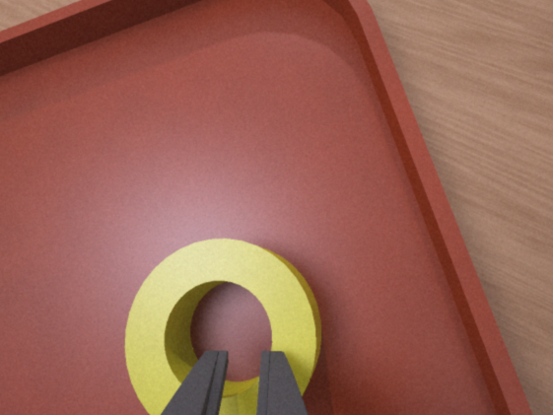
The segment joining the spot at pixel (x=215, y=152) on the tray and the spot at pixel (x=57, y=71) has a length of 79 mm.
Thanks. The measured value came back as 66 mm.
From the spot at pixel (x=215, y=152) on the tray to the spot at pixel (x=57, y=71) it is 66 mm.
